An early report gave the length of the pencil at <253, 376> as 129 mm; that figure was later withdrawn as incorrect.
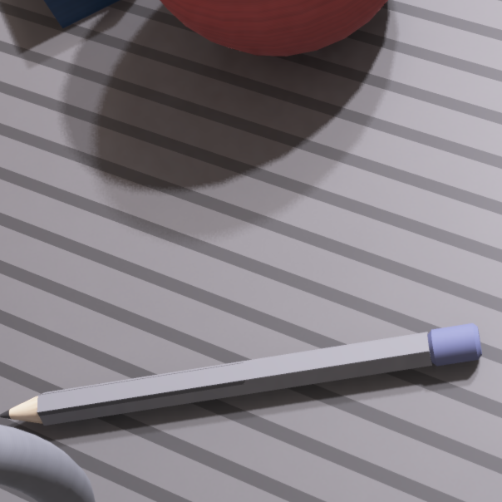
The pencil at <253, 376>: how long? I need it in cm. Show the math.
Depth ≈ 25.9 cm
Opposite edges: (0, 416), (479, 340)
Apparent size = √((479 − 0)² + (416 − 340)²) = 485 px
Focal length ≈ 1080 px
True size = depth × apparent size / focal length = 25.9 × 485 / 1080 = 11.6 cm
